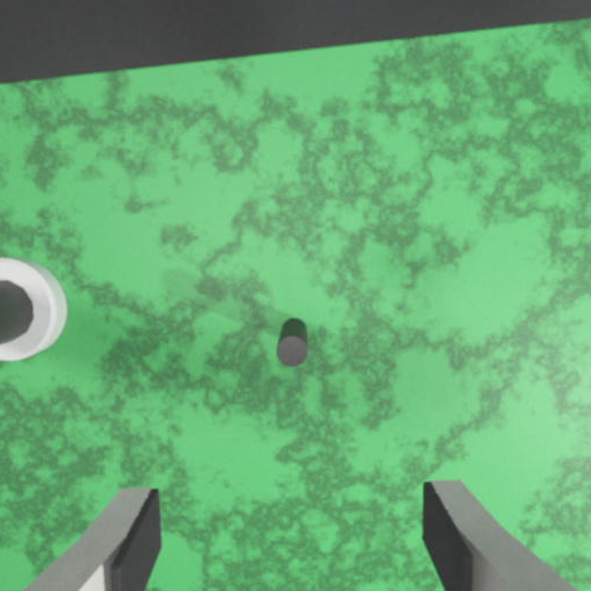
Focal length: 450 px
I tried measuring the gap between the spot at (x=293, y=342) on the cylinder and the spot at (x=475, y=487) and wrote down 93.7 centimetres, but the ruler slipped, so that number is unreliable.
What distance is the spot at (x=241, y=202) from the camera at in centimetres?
roughly 39.3 centimetres
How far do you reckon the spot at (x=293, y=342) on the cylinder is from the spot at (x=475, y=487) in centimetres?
roughly 24.2 centimetres
